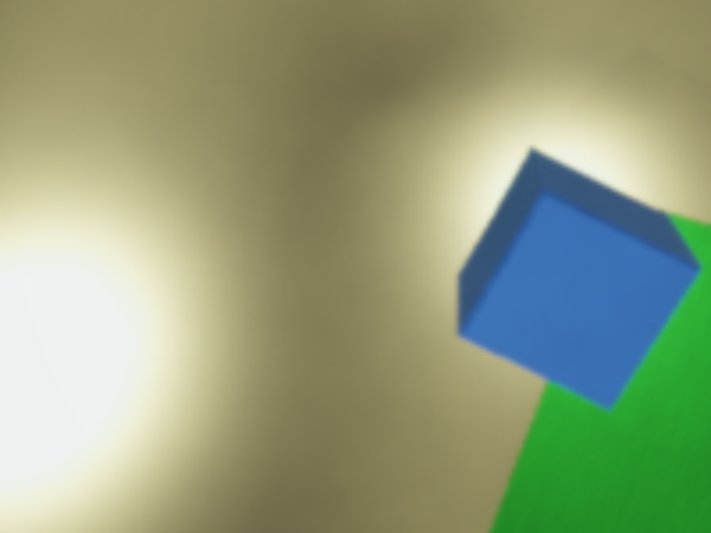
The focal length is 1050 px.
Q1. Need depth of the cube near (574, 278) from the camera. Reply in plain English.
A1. In camera coordinates, the cube near (574, 278) has a depth of 25.6 cm.

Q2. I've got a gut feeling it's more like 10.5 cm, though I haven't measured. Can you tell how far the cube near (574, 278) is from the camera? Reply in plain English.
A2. The camera is separated from the cube near (574, 278) by 25.6 cm.

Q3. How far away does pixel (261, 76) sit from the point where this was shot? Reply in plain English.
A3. The camera sees pixel (261, 76) at a depth of 29.1 cm.

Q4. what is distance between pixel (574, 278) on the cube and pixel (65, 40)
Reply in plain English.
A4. In the real scene, pixel (574, 278) on the cube and pixel (65, 40) are separated by 15.4 cm, point to point.

